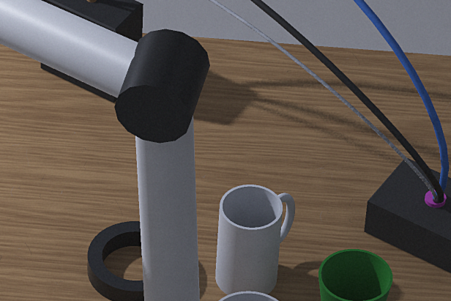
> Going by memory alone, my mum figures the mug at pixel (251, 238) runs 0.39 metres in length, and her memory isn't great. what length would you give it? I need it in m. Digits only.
0.12
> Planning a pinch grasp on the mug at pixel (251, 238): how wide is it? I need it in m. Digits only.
0.07
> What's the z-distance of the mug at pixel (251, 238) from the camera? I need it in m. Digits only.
3.27
